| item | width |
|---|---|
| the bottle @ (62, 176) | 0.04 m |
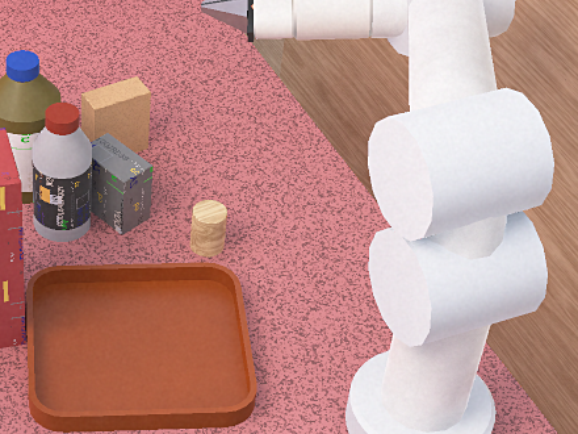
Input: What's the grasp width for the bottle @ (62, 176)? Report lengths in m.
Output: 0.04 m
